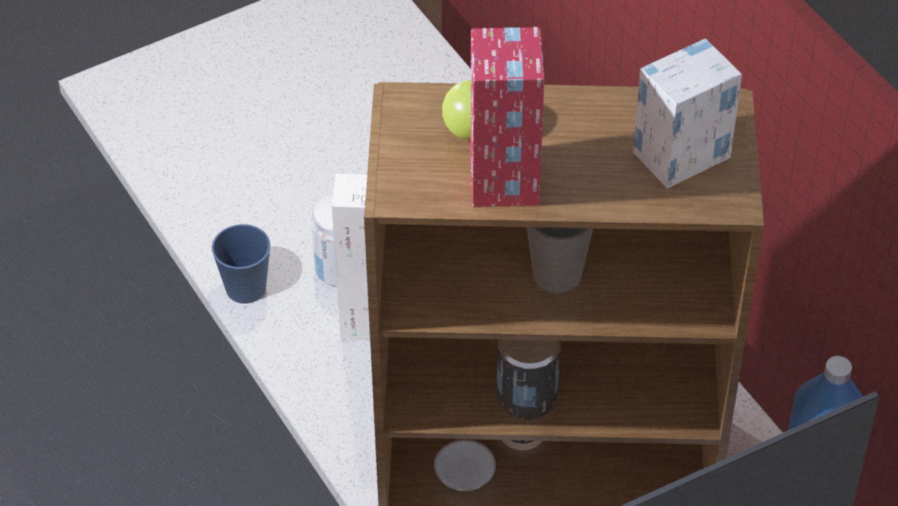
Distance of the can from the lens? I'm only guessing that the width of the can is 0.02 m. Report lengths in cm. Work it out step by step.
Real size ≈ 7.3 cm
Endpoints: (497, 379), (558, 380)
Size in the image = √((558 - 497)² + (380 - 379)²) = 61 px
Focal length ≈ 2170 px
Distance = focal length · real size / size in the image = 2170 · 7.3 / 61 = 259.7 cm
